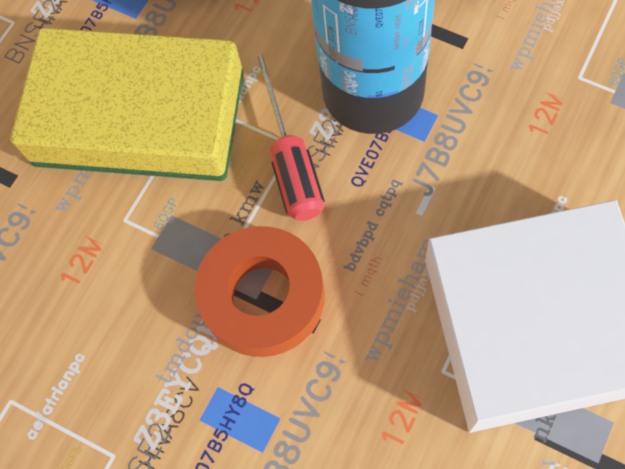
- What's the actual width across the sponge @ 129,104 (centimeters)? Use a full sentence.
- Measured across, the sponge @ 129,104 comes to 7.8 centimeters.
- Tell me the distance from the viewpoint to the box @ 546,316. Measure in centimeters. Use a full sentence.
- The z-distance from the camera to the box @ 546,316 is 39.5 centimeters.
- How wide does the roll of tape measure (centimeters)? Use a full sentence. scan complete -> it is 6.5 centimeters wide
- The span of the roll of tape from edge to edge is 6.5 centimeters.
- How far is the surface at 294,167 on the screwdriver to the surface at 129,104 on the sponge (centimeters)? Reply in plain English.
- Straight-line distance, the surface at 294,167 on the screwdriver to the surface at 129,104 on the sponge: 9.6 centimeters.
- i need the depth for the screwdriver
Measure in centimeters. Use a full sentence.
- Seen from the camera, the screwdriver lies at a depth of 44.1 centimeters.
